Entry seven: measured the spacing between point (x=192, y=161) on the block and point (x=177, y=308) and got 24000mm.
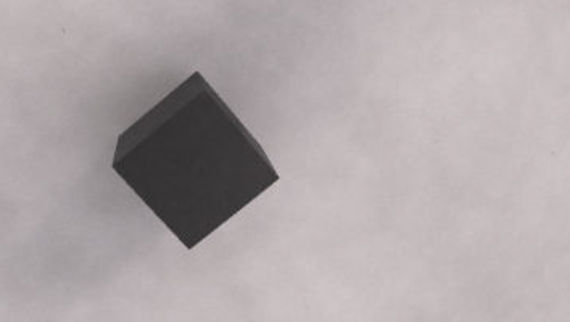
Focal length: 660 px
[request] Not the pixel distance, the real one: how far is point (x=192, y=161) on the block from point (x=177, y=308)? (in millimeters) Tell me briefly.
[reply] Roughly 84mm. The 24000mm figure must have the wrong number or unit.
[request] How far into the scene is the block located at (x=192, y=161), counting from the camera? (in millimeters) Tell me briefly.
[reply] Somewhere near 207mm.
